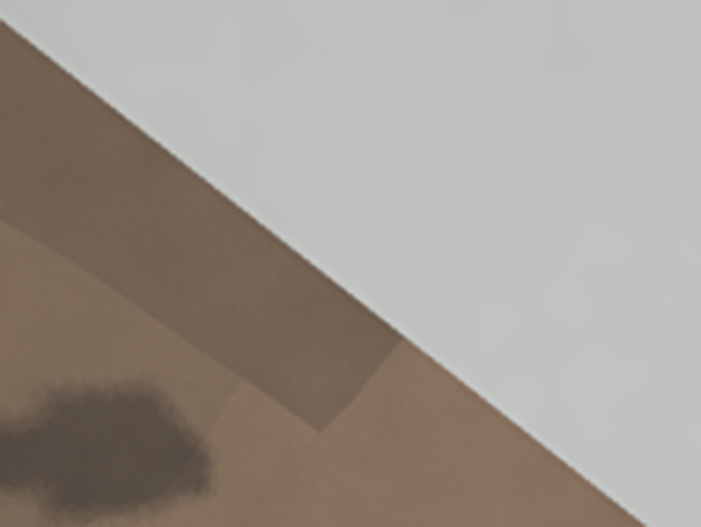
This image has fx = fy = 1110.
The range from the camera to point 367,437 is 229 mm.
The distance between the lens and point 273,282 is 222 mm.
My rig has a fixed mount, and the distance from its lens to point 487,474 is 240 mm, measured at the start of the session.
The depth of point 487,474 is 240 mm.
